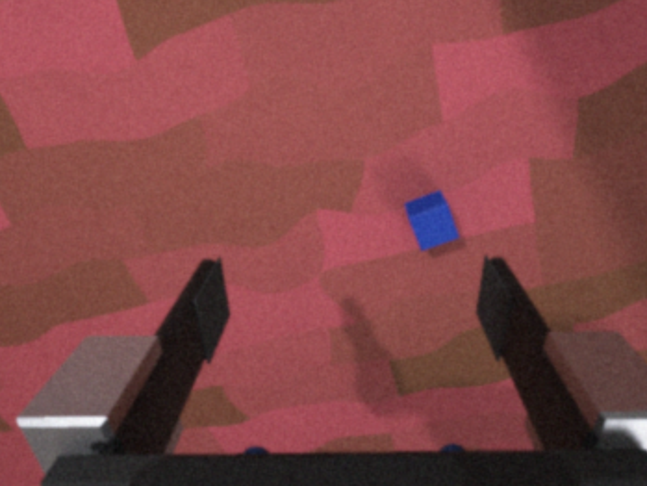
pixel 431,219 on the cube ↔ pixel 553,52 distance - 101 mm.
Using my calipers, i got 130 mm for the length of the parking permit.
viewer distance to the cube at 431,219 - 206 mm.
